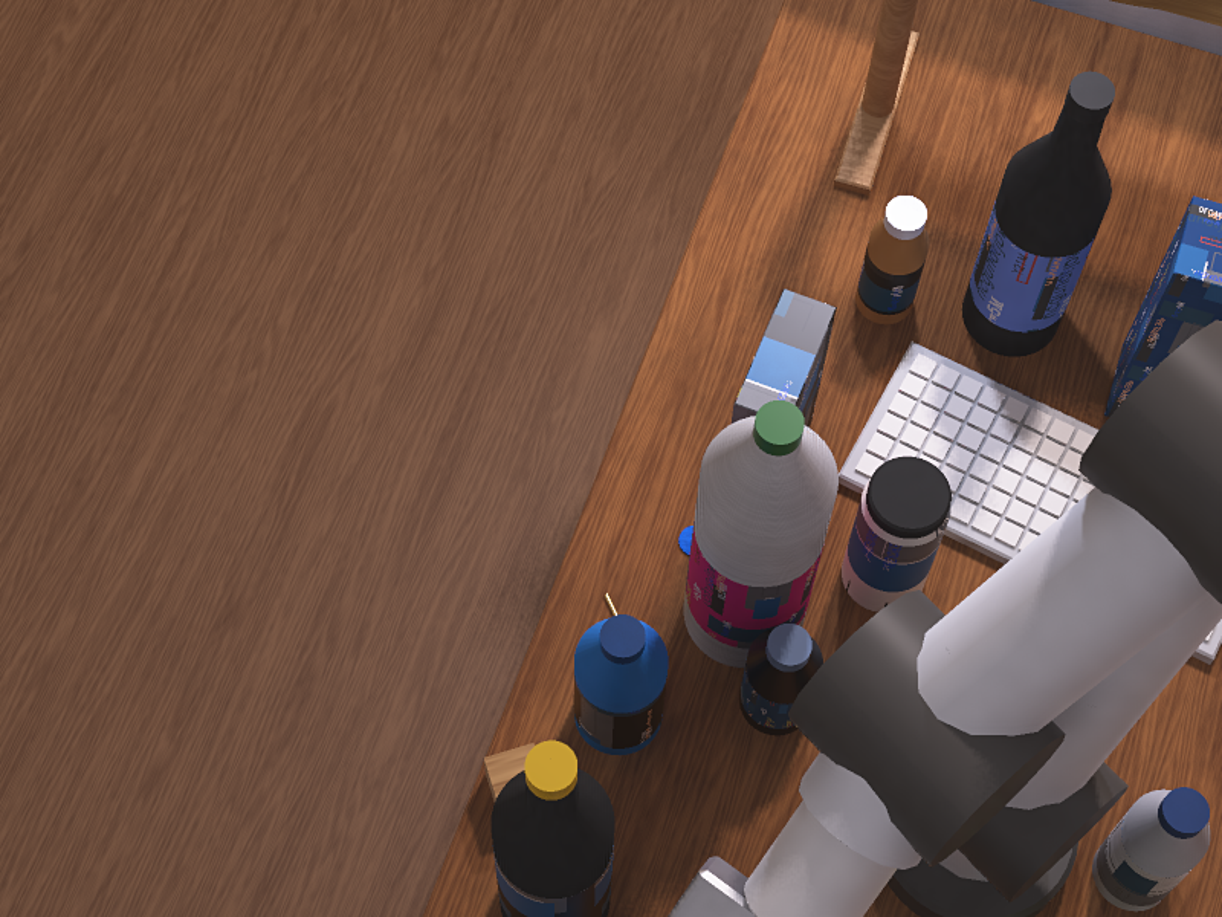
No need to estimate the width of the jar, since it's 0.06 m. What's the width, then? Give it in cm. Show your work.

Actual size ≈ 6.0 cm (from the question)
Answer: 6.0 cm
